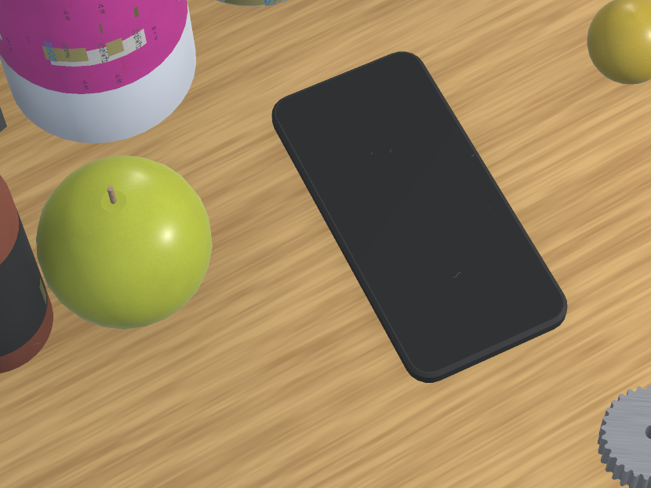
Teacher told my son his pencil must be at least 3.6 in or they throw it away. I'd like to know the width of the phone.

3 in.

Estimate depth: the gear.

28.2 in.

